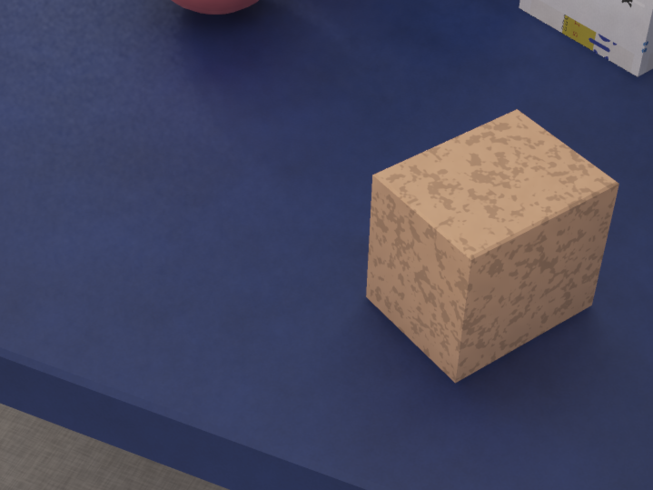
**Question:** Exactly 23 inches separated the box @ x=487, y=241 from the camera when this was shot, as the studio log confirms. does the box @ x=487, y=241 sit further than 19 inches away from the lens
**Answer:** yes

